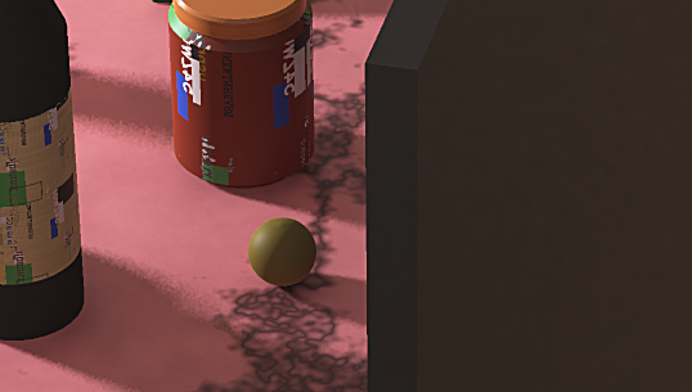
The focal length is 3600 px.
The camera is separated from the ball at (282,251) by 2.07 m.
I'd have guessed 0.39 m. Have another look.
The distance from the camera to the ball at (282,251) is 2.07 m.
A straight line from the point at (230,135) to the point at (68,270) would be 0.16 m long.
